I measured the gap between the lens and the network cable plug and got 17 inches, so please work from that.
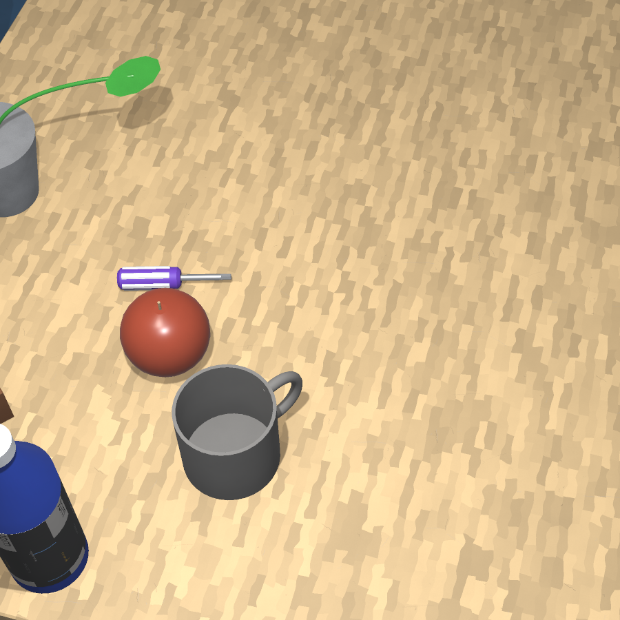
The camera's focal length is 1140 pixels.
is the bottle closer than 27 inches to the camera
No
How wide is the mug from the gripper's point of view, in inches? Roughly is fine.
4 inches
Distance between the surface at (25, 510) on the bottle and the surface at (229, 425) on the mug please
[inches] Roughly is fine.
10 inches
